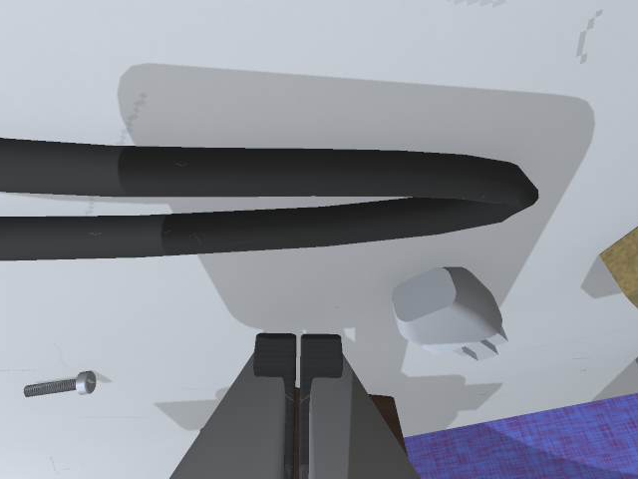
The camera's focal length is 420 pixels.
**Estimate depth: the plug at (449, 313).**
approximately 8.1 centimeters

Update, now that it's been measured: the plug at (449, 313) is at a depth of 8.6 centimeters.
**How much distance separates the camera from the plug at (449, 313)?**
8.6 centimeters

